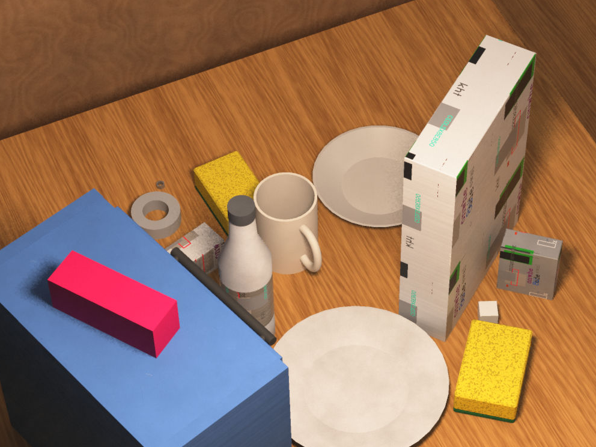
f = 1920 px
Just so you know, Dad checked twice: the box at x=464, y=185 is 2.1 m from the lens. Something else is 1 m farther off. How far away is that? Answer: 3.1 m
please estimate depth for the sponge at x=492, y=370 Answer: 2.23 m
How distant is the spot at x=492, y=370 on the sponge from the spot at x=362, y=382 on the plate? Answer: 0.15 m
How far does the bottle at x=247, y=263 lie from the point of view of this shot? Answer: 2.17 m
